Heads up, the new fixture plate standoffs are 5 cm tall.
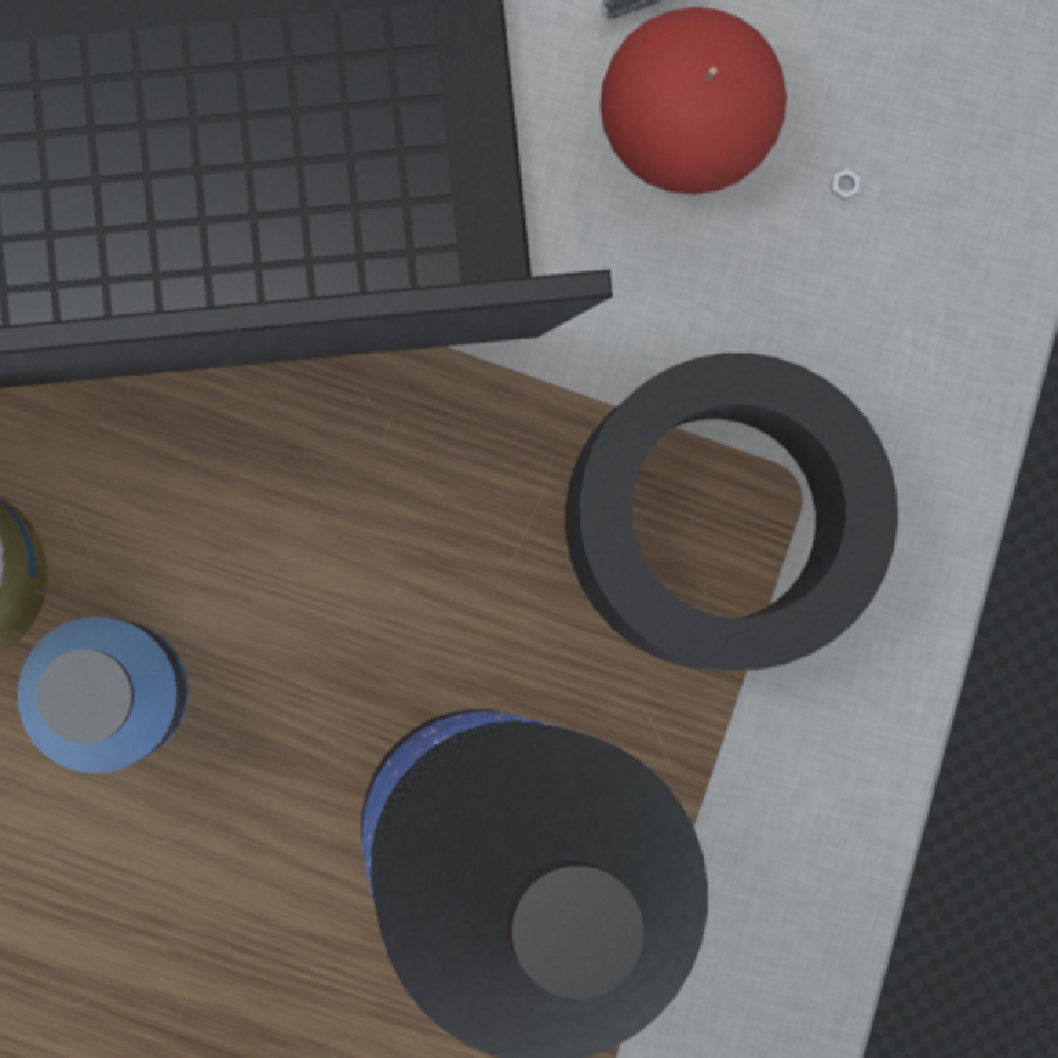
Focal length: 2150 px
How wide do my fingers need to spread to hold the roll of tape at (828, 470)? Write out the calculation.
Depth ≈ 76.9 cm
Opposite edges: (565, 511), (897, 511)
Apparent size = 897 - 565 = 332 px
Physical size = depth · apparent size / focal length = 76.9 · 332 / 2150 = 11.9 cm
